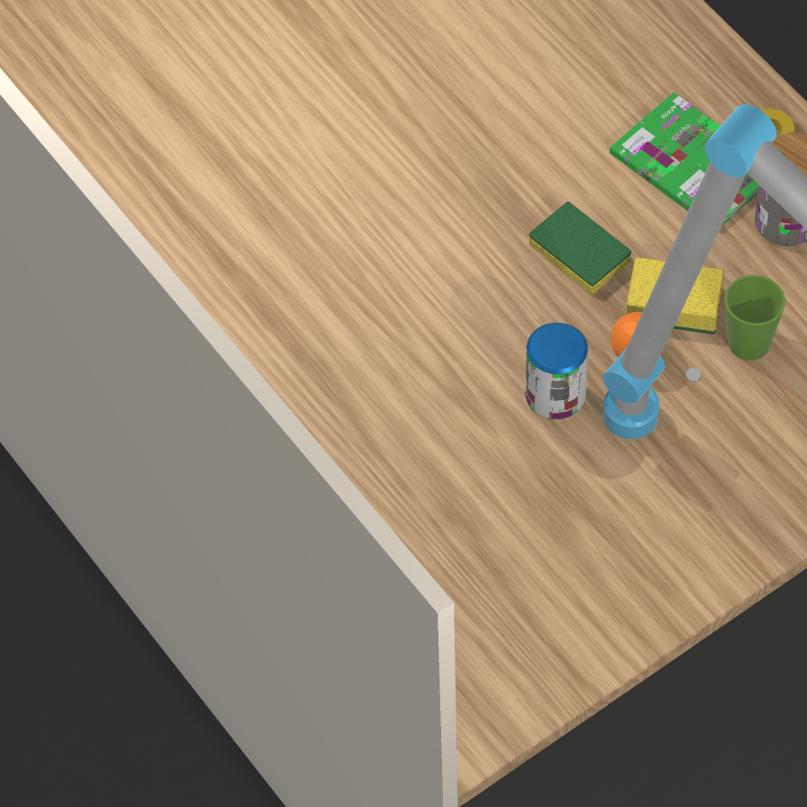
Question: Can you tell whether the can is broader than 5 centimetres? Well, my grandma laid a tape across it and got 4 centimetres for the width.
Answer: No.

